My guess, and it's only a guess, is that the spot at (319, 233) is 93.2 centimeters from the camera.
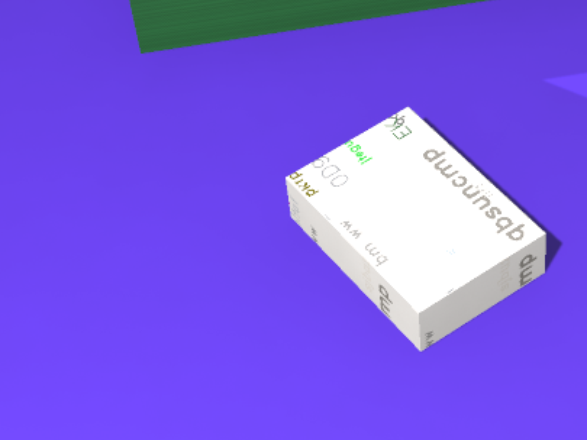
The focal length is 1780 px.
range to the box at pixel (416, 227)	73.1 centimeters.
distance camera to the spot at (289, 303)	74.6 centimeters.
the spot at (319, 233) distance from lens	75.5 centimeters.
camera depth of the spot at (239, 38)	85.1 centimeters.
